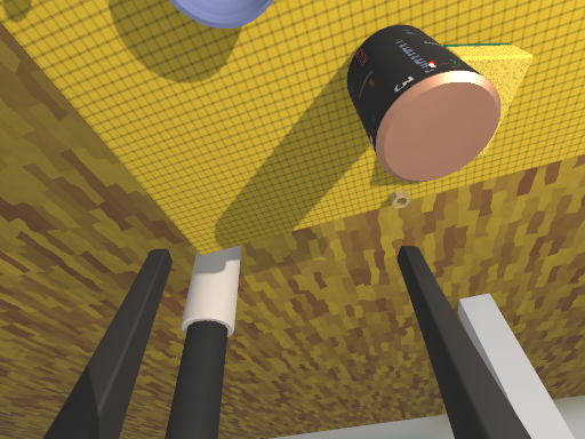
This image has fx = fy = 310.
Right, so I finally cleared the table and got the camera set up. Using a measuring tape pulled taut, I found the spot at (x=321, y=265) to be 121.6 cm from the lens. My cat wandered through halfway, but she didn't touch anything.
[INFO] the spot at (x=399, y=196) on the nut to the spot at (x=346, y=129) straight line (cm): 8.4
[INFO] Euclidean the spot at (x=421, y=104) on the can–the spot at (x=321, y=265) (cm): 110.5
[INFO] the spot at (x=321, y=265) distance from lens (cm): 121.6
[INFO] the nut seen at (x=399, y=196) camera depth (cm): 28.2
